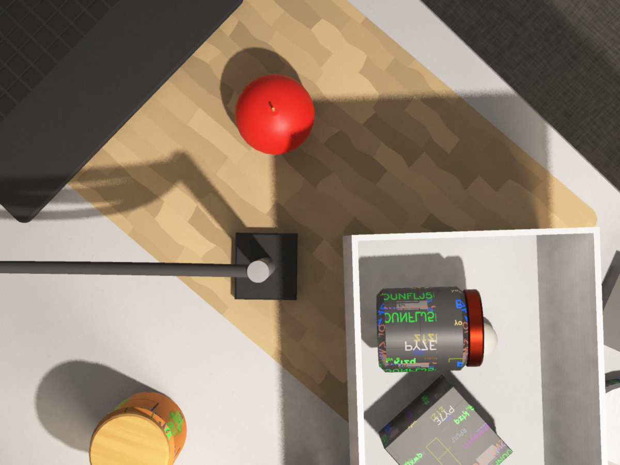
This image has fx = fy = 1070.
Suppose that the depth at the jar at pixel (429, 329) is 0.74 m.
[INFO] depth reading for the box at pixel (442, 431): 0.75 m
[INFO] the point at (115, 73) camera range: 0.81 m
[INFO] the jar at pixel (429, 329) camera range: 0.74 m
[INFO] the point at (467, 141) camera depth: 0.82 m
